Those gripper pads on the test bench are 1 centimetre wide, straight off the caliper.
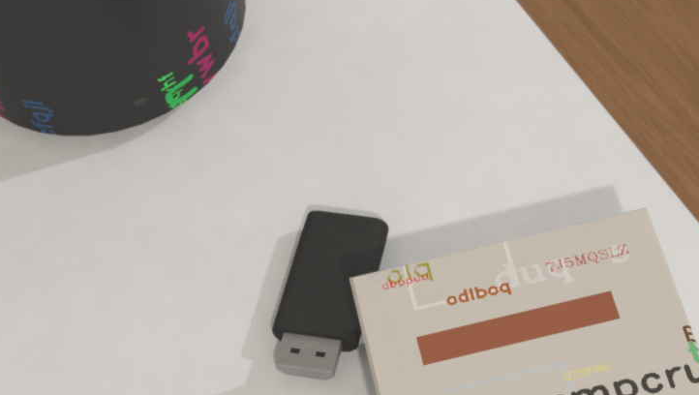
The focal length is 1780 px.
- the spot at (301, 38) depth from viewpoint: 48 centimetres.
